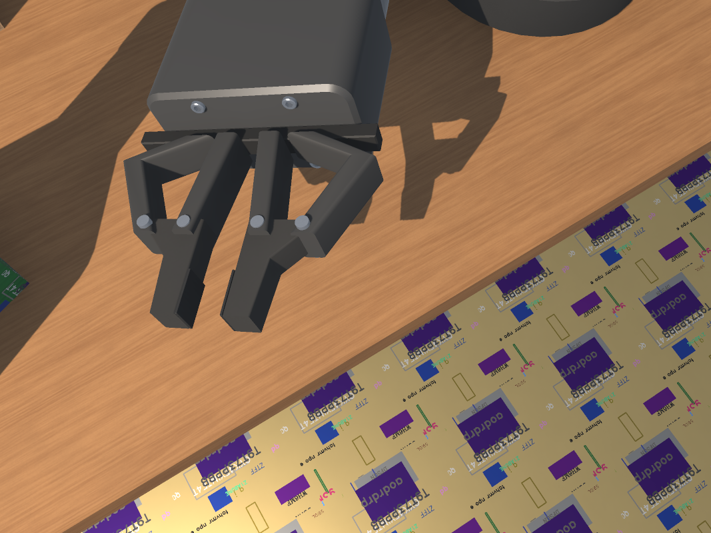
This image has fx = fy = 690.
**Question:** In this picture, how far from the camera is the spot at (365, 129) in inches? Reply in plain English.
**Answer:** Around 9.1 inches.

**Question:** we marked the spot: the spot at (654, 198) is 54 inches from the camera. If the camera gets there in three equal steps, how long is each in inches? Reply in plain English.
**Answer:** It works out to 18 inches.

